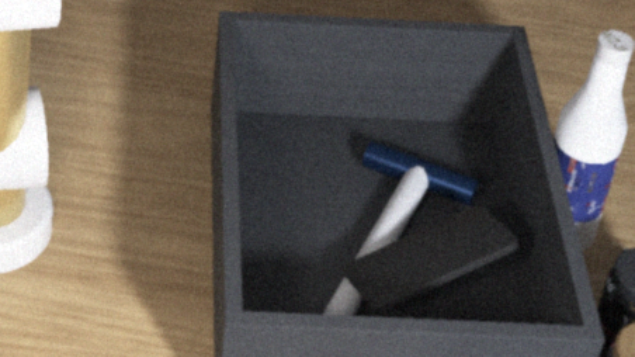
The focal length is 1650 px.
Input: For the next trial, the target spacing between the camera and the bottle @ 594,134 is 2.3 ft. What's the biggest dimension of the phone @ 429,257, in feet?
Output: 0.5 ft.
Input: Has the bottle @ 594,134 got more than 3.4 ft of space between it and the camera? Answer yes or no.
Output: Yes.
